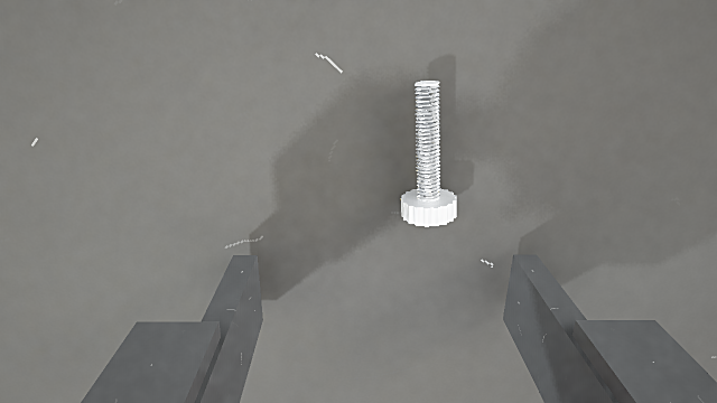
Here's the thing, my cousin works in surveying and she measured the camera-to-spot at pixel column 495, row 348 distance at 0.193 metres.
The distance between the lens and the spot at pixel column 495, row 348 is 0.193 metres.
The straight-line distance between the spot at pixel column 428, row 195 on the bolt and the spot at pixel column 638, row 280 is 0.099 metres.
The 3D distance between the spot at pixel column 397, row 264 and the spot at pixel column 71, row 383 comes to 0.155 metres.
